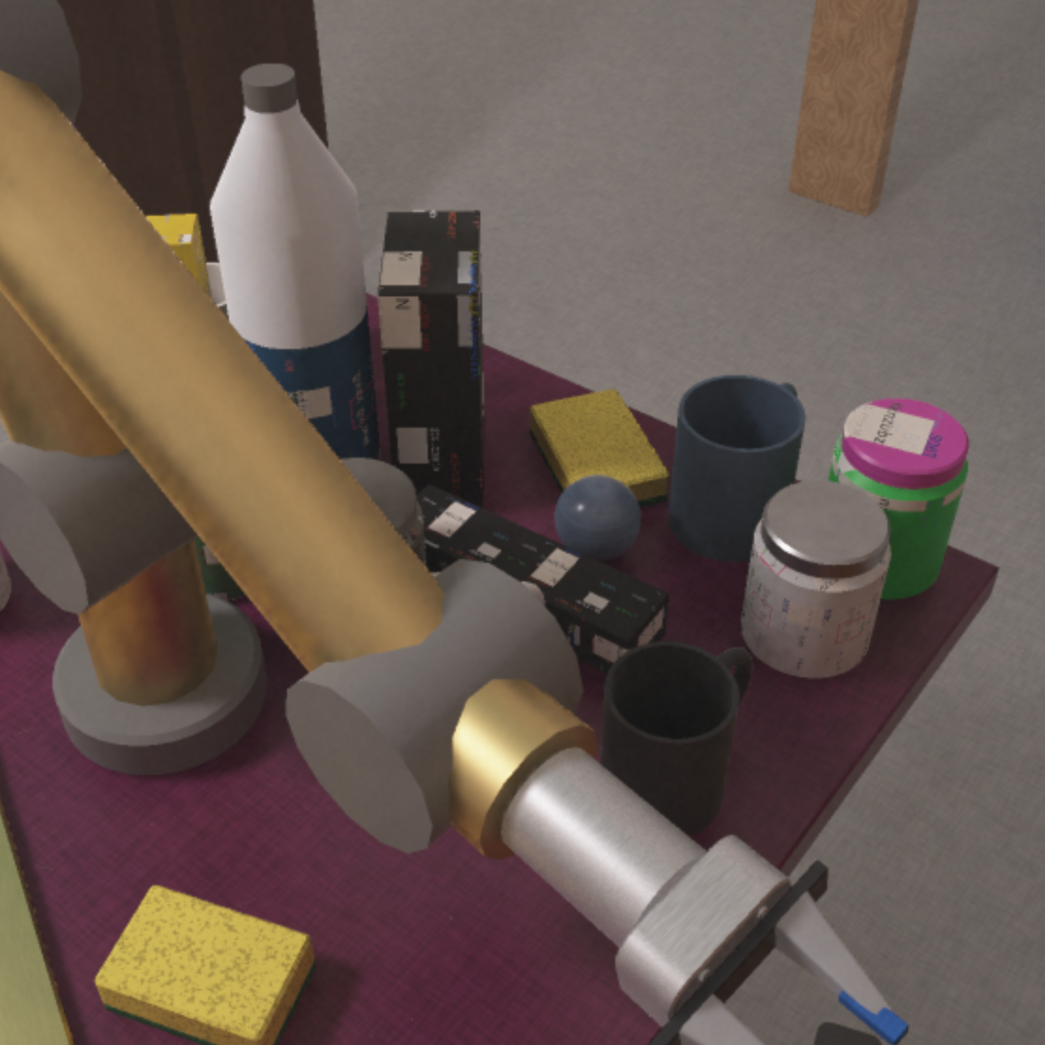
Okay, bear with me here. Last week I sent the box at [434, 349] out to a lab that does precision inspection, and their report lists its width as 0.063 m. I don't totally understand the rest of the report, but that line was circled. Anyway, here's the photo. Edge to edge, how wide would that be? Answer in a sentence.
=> The physical width of the box at [434, 349] comes out to 0.063 m.
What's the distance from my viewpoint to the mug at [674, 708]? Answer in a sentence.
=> Along the camera's viewing axis, the mug at [674, 708] is 0.794 m out.
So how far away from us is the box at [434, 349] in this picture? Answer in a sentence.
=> The depth of the box at [434, 349] is 0.875 m.
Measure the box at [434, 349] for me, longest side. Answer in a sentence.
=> Along its longest axis, the box at [434, 349] measures 0.18 m.
